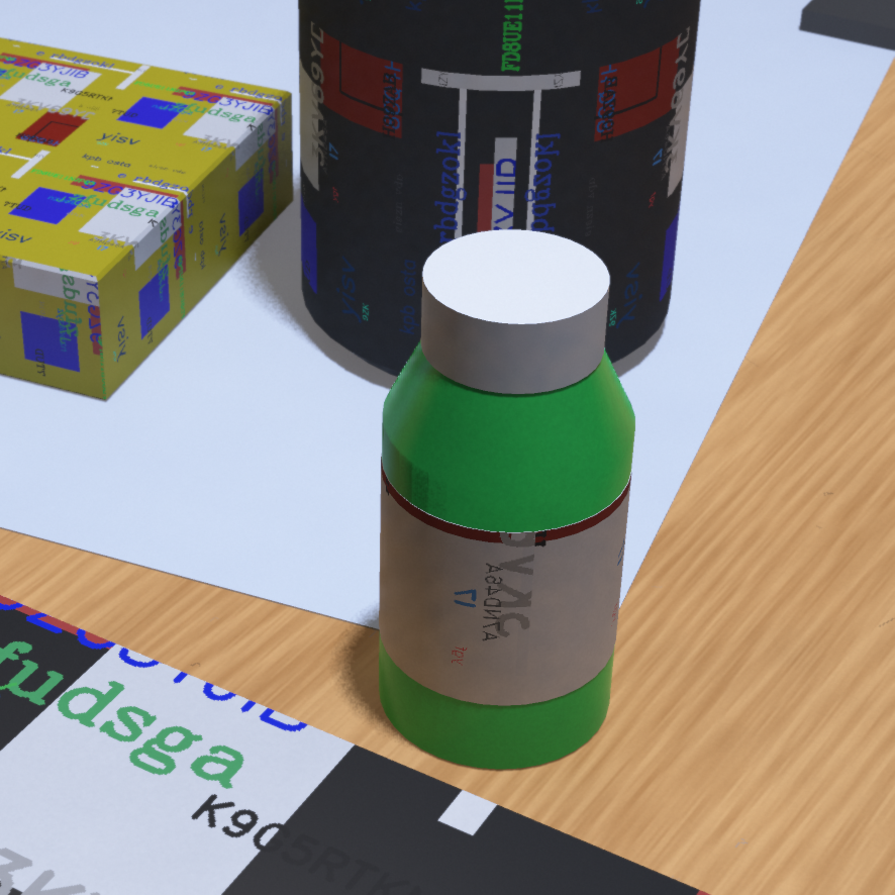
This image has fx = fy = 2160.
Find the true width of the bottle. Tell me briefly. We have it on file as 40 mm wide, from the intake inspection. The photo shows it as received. 40 mm wide.
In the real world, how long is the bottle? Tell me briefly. 92 mm end to end.
